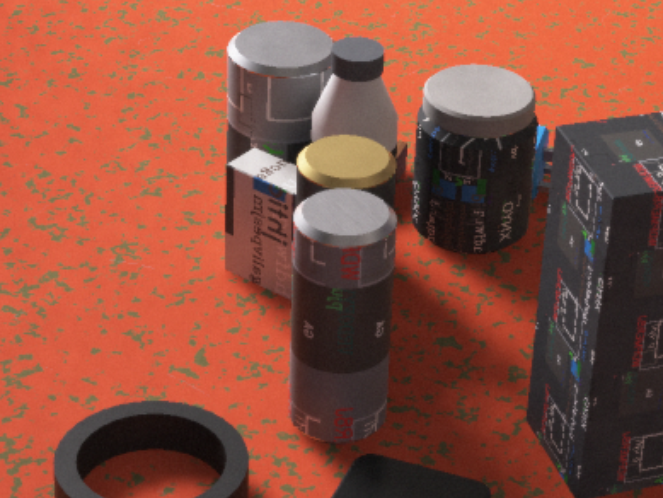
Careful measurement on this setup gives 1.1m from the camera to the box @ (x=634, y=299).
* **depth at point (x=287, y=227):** 1.29m
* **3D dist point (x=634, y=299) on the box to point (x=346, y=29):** 0.55m
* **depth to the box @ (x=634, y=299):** 1.1m
